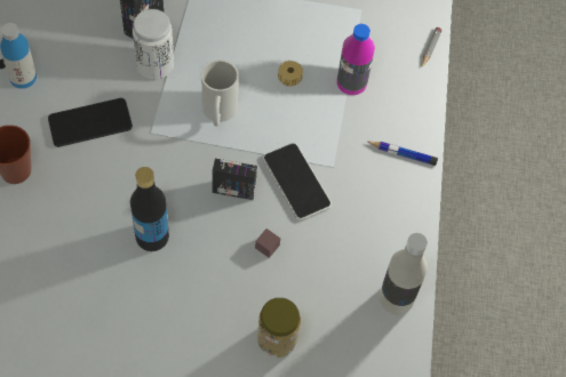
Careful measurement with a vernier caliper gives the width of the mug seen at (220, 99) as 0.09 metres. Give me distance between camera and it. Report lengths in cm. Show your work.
Real span ≈ 9.0 cm (your figure)
Endpoints: (201, 93), (237, 93)
Span in pixels = 237 − 201 = 36 px
Focal length ≈ 1080 px
Distance = focal length × real span ÷ span in pixels = 1080 × 9.0 ÷ 36 = 270.0 cm
